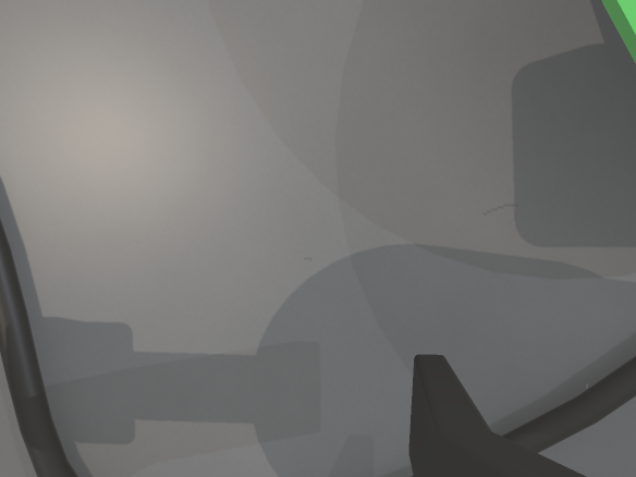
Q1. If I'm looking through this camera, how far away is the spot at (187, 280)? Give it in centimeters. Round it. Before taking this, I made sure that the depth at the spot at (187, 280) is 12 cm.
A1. 12

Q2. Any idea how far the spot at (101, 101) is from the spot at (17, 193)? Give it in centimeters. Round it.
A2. 3

